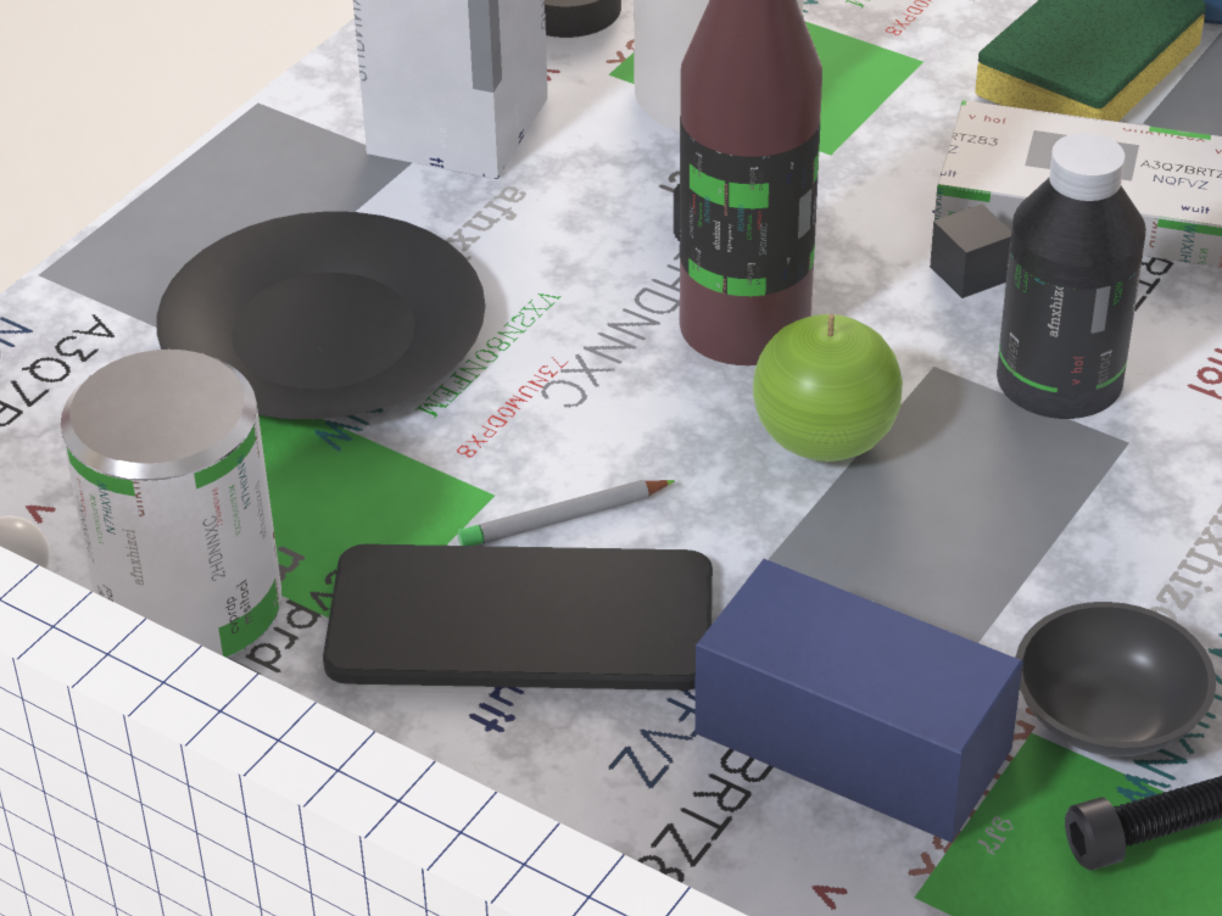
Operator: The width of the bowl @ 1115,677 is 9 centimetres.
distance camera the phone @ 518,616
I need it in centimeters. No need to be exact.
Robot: It's 134 centimetres away.
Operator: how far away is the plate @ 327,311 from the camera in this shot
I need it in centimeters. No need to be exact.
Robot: Depth: 152 centimetres.
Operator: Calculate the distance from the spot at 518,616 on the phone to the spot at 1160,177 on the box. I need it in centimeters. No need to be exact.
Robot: It comes to 49 centimetres.
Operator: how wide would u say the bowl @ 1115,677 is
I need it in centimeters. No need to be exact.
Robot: 9 centimetres wide.
